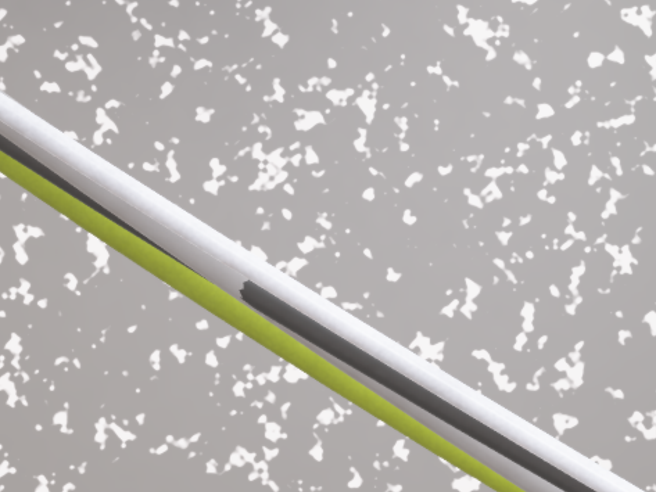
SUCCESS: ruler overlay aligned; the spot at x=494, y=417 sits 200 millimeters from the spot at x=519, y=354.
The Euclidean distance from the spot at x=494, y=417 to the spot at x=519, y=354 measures 200 millimeters.
